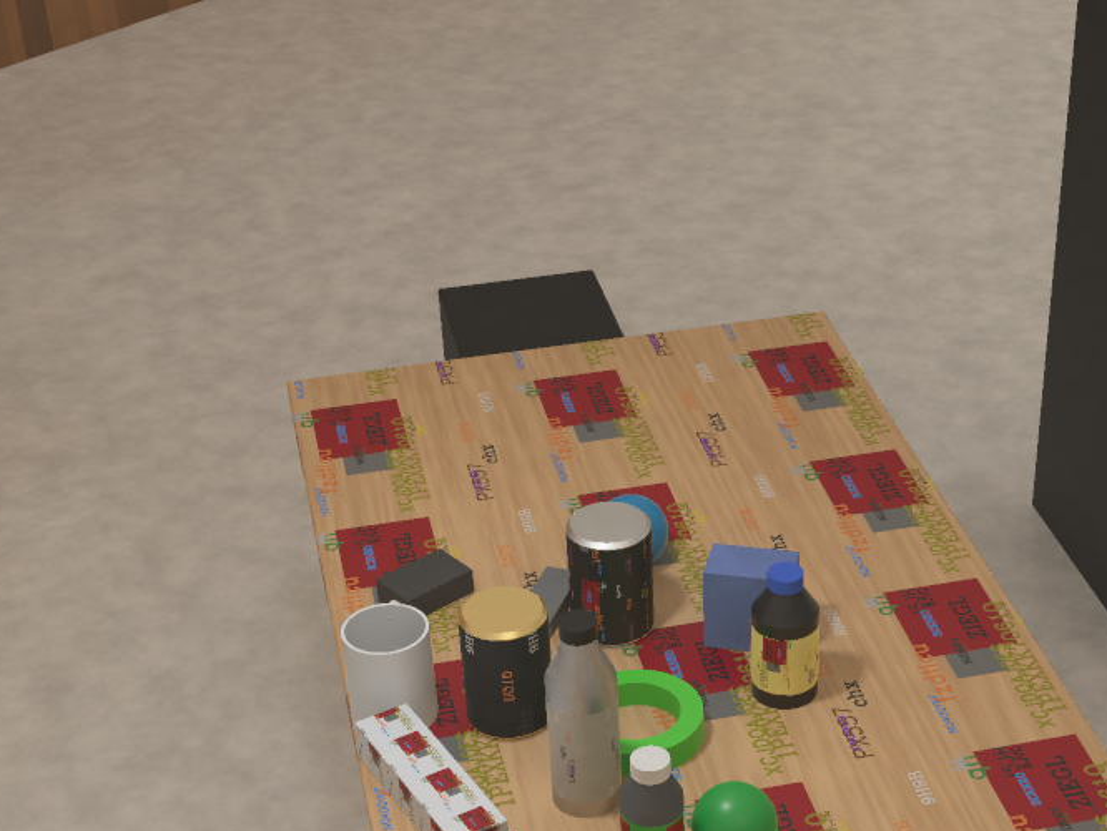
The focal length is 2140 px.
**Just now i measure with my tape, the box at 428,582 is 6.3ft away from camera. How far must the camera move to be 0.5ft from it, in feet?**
5.8ft

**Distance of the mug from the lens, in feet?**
5.7ft

